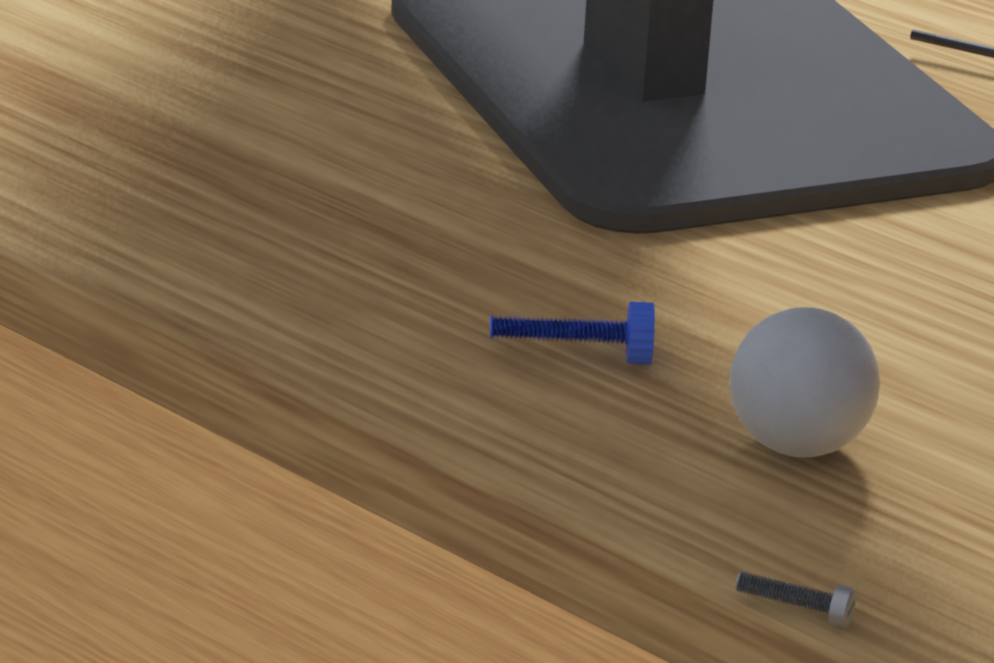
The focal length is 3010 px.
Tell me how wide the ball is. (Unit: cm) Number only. 4.3
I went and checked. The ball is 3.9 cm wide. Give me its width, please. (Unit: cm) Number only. 3.9
